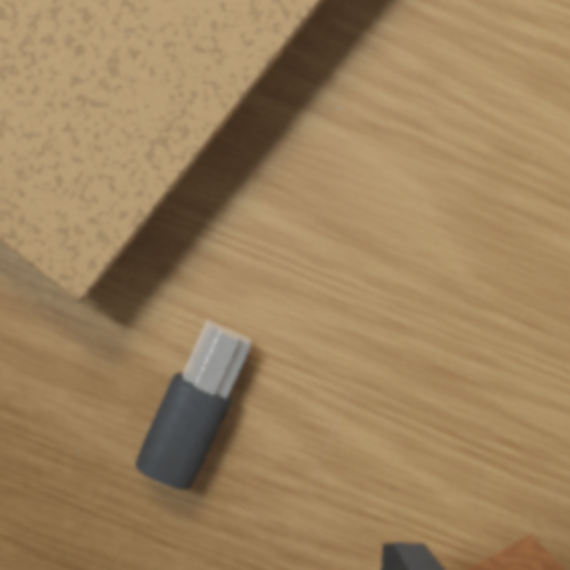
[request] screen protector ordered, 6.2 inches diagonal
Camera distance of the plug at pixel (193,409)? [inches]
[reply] Estimated at 7.6 inches.
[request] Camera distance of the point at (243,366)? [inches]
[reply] Around 8.1 inches.
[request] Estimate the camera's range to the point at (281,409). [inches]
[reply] Close to 8.2 inches.
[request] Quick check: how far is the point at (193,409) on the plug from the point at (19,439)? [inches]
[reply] Somewhere around 1.9 inches.
